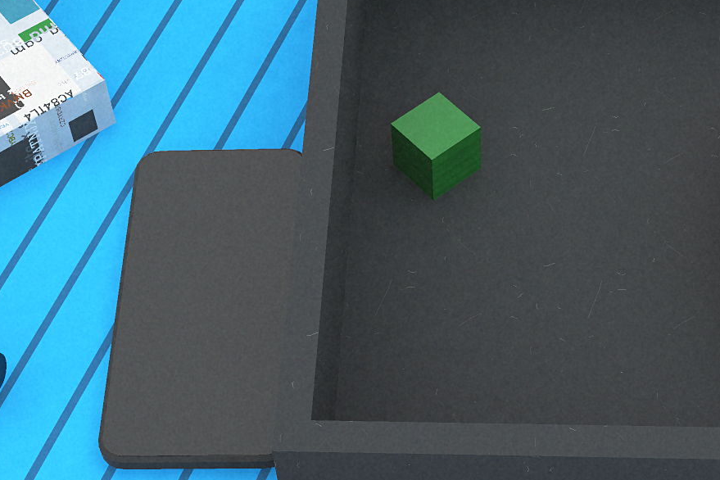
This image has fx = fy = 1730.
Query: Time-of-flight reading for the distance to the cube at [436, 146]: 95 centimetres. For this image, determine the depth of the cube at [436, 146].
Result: 95 centimetres
